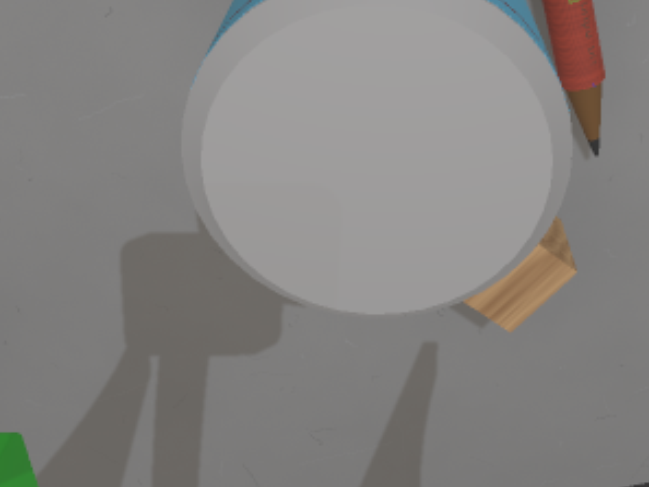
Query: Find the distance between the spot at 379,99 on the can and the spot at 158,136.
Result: Approximately 0.156 meters.
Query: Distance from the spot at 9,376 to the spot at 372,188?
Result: Approximately 0.238 meters.
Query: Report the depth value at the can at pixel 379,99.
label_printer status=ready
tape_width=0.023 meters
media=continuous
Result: Approximately 0.137 meters.
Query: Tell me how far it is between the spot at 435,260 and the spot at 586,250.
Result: Approximately 0.157 meters.
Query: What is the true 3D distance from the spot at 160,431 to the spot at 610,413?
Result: Approximately 0.175 meters.
